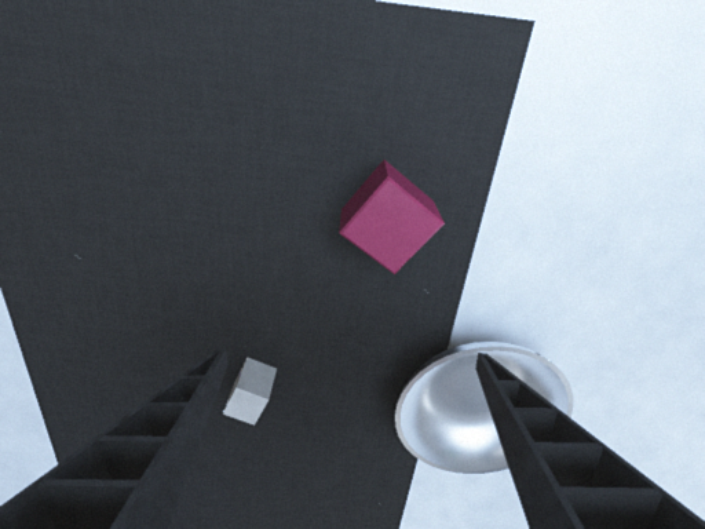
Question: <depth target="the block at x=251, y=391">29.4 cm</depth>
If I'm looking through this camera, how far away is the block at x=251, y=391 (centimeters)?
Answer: 29.4 cm.

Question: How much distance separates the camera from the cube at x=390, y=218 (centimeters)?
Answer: 22.3 cm.

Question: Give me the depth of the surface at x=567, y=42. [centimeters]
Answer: 22.1 cm.

